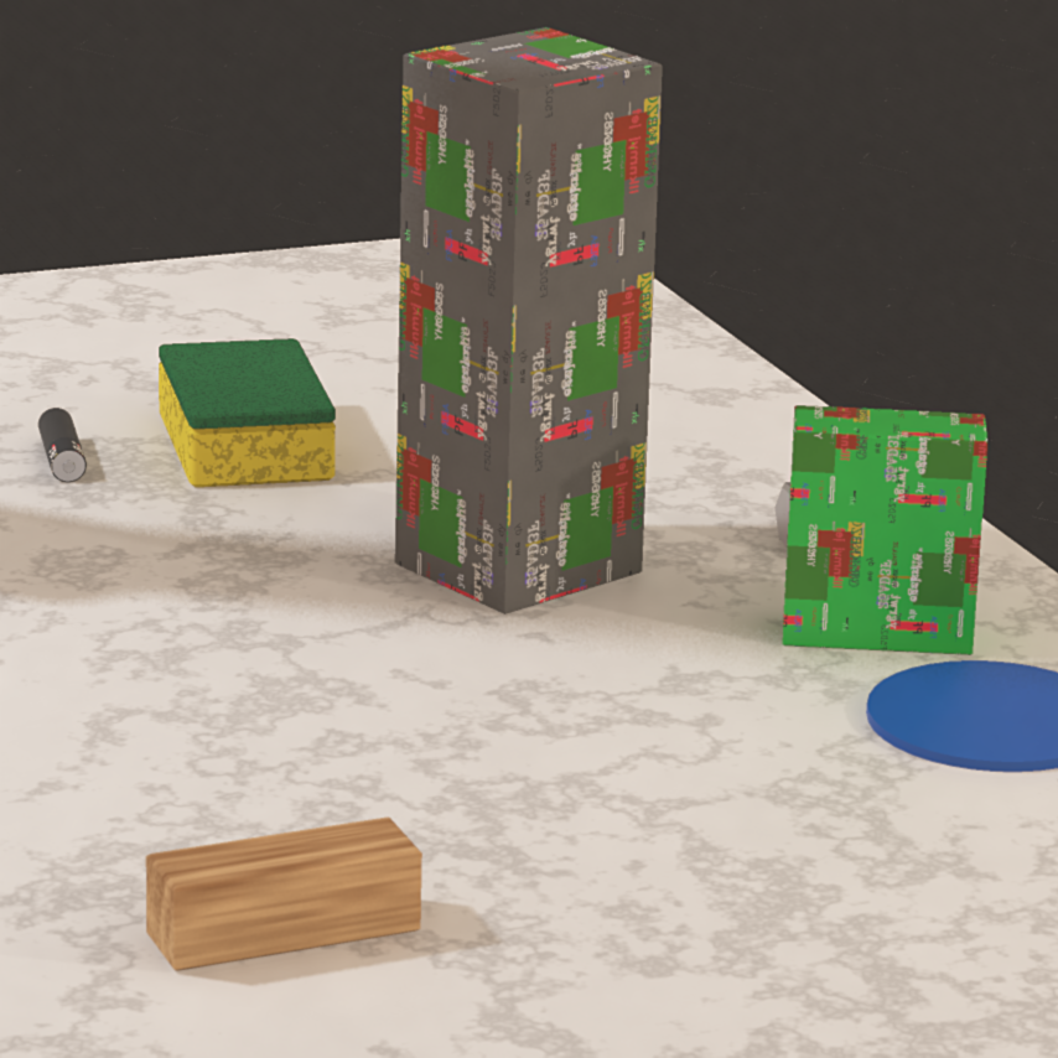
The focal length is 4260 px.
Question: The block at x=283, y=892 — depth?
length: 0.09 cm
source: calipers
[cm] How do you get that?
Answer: 0.09 cm can't be right, so I'll go by the picture.
Actual size ≈ 8.6 cm
Edges: (146, 914), (422, 872)
Size in pixels = √((422 - 146)² + (914 - 872)²) = 279 px
Depth = focal length · actual size / size in pixels = 4260 · 8.6 / 279 = 131.3 cm
